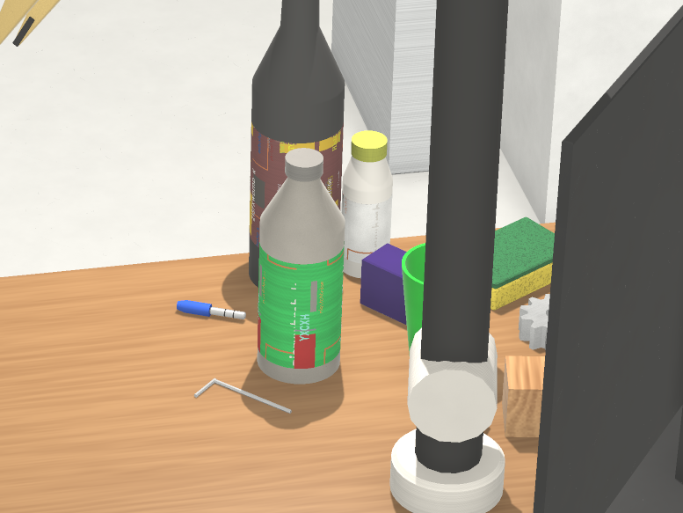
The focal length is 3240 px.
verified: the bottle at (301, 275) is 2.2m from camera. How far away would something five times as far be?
It works out to 11m.
